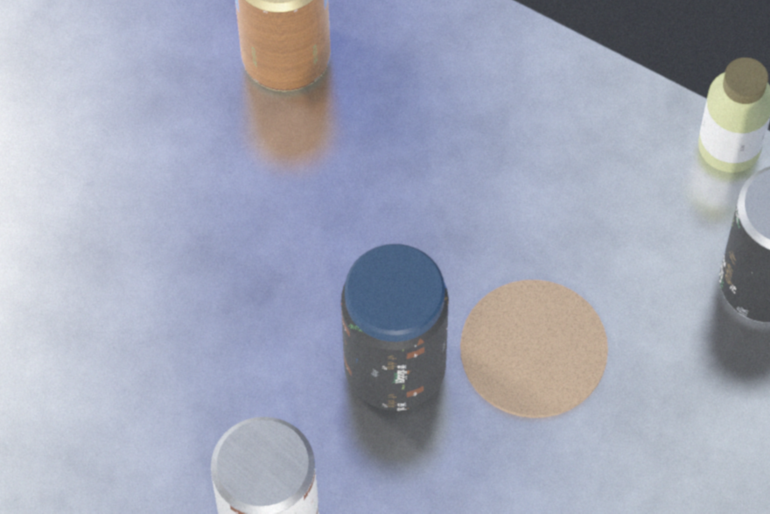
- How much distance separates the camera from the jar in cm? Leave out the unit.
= 168
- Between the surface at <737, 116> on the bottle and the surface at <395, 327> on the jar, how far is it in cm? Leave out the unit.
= 31
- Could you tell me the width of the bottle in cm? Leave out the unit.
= 4
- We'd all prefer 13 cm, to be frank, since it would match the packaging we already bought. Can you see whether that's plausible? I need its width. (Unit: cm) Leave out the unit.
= 4
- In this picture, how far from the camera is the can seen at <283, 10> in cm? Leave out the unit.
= 180
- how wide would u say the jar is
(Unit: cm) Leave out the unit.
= 7
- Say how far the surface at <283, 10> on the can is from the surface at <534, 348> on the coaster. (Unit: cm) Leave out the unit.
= 29
